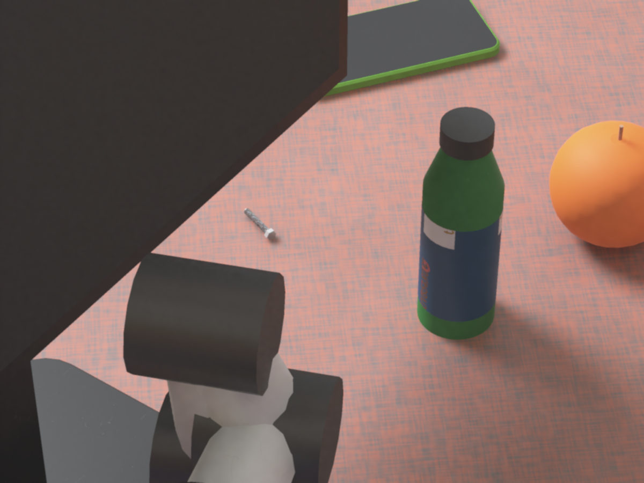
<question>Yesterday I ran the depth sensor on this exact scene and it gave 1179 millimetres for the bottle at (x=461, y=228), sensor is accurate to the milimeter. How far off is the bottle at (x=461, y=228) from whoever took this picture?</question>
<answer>1179 millimetres.</answer>
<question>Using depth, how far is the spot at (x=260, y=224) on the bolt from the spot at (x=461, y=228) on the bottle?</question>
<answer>170 millimetres.</answer>
